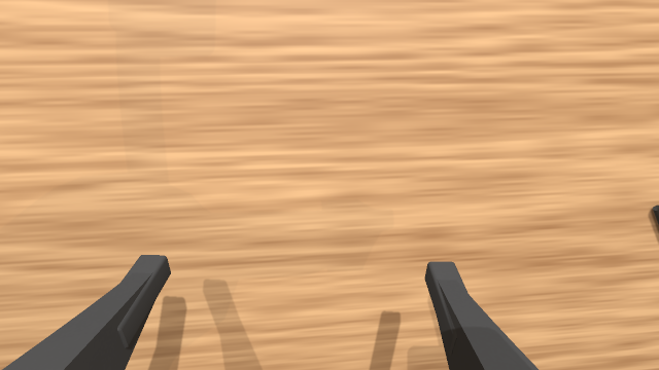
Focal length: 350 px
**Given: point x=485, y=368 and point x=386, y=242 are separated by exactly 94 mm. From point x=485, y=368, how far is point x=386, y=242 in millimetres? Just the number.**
94

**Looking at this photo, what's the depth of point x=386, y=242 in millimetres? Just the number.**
178

